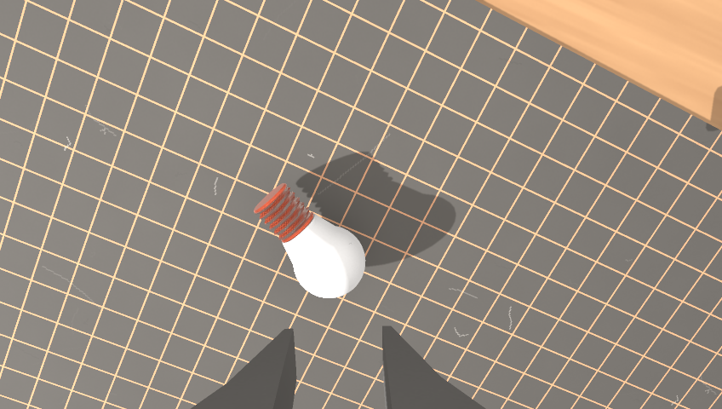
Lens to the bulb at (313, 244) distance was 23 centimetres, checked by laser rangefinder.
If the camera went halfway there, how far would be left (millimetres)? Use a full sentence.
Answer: Going by the figure you gave, it's 115 mm.
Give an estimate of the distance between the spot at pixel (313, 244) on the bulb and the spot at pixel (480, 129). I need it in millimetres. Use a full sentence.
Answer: Measured point to point, the spot at pixel (313, 244) on the bulb and the spot at pixel (480, 129) are 91 mm apart.
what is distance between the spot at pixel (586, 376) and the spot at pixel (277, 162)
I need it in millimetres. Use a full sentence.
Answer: The vector from the spot at pixel (586, 376) to the spot at pixel (277, 162) has a length of 196 mm.
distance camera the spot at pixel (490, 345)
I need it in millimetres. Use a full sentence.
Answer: The distance from the camera to the spot at pixel (490, 345) is 280 mm.
